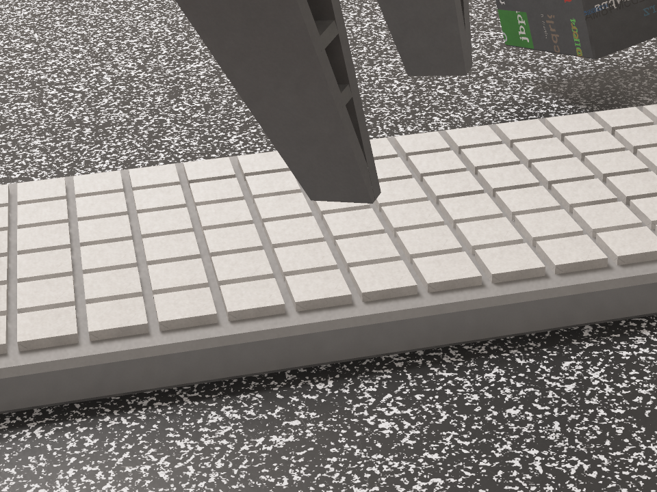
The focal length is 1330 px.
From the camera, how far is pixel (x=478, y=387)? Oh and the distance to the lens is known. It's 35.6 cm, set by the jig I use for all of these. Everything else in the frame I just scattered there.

35.6 cm

